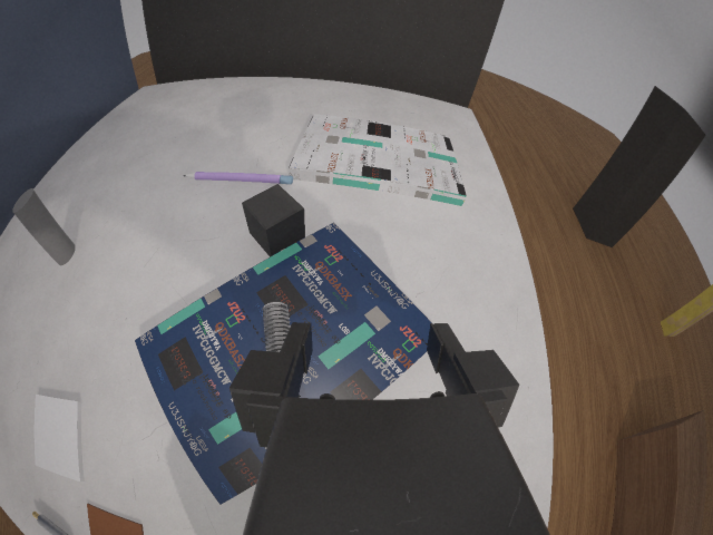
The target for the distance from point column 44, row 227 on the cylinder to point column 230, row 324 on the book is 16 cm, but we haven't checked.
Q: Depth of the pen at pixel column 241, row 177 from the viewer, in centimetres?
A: 24.6 cm.
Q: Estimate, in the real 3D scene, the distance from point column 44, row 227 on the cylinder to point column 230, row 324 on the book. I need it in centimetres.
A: 21 cm.
